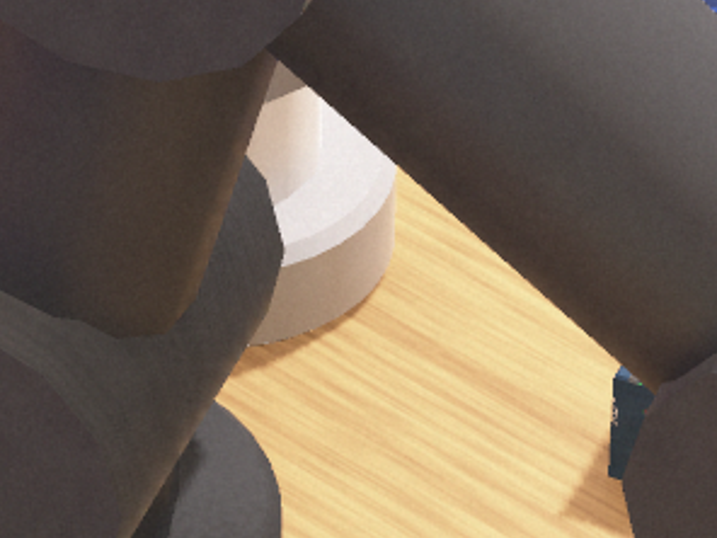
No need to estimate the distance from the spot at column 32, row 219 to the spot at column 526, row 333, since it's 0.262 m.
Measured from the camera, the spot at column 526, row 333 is 1.372 m away.
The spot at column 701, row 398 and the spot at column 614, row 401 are 0.176 m apart.
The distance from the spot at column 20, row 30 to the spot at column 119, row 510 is 0.143 m.
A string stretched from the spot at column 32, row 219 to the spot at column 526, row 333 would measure 0.262 m.
